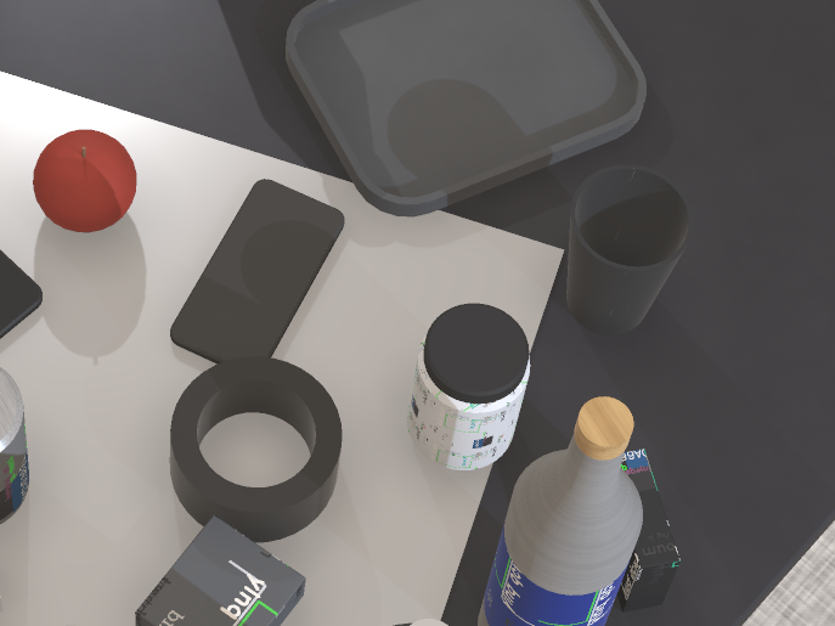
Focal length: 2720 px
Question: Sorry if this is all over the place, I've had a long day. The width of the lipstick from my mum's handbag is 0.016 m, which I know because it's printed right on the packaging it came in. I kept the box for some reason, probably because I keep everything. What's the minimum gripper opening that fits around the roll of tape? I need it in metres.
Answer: 0.11 m.

